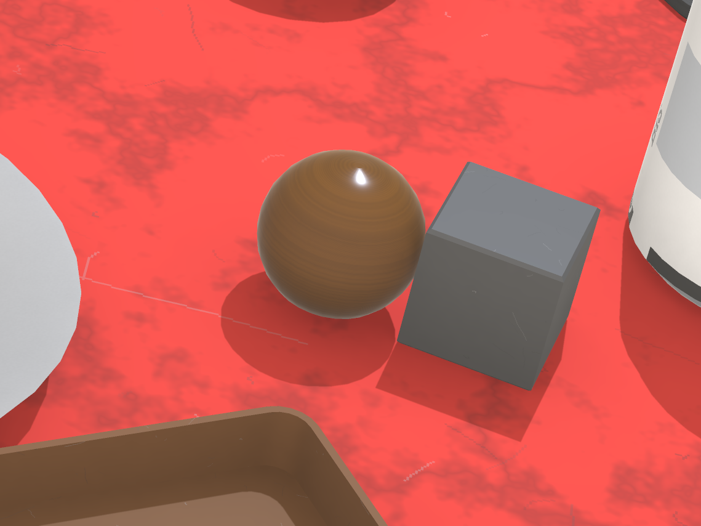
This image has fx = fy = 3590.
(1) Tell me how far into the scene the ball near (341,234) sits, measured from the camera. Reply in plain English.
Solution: The z-distance from the camera to the ball near (341,234) is 103.9 cm.
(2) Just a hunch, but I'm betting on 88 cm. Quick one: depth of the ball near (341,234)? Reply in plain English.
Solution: Along the camera's viewing axis, the ball near (341,234) is 103.9 cm out.
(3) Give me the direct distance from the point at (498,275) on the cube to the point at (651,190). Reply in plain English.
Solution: A string stretched from the point at (498,275) on the cube to the point at (651,190) would measure 9.1 cm.
